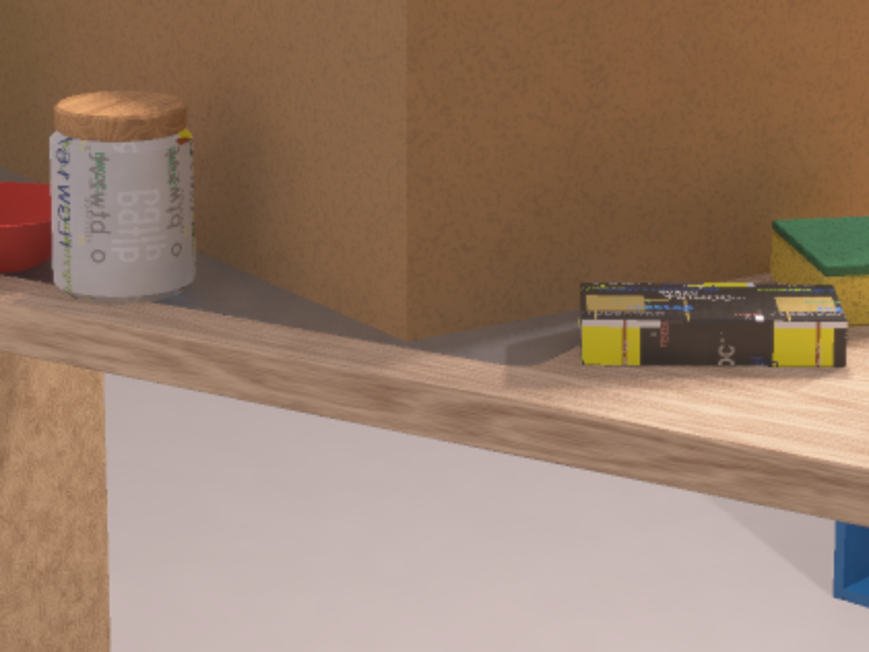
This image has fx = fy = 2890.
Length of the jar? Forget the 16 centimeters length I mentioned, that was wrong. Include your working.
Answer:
Depth ≈ 164.1 cm
Edges: (120, 91), (124, 301)
Size in the image = √((124 - 120)² + (301 - 91)²) = 210 px
Physical size = depth · size in the image / focal length = 164.1 · 210 / 2890 = 11.9 cm
